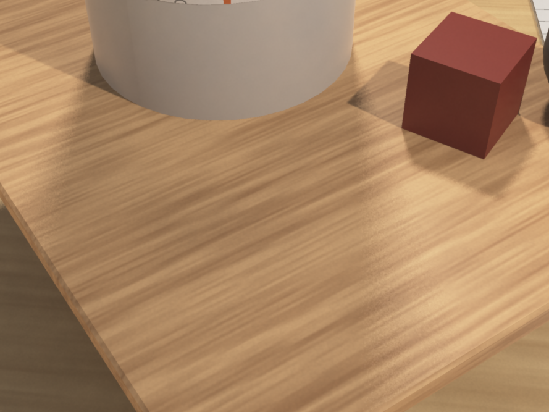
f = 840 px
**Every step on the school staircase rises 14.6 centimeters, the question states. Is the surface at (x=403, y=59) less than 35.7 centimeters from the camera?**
Yes

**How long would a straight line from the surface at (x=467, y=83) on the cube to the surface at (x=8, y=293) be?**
About 17.6 centimeters.

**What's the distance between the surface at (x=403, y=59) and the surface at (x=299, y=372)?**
It's about 13 centimeters.

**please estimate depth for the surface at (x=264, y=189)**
Estimated at 23.5 centimeters.

